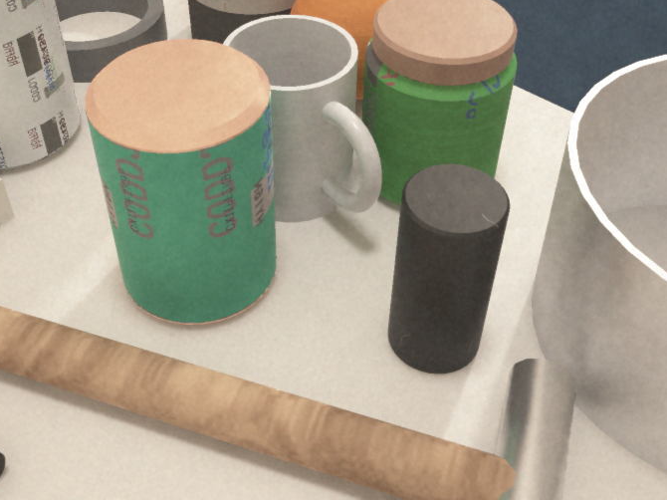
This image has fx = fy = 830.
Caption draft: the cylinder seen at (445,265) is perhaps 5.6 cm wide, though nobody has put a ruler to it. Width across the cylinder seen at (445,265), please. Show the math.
Depth ≈ 32.9 cm
Edge pixels: (396, 259), (494, 278)
Apparent size = √((494 − 396)² + (278 − 259)²) = 100 px
Actual size = depth × apparent size ÷ focal length = 32.9 × 100 ÷ 830 = 4.0 cm
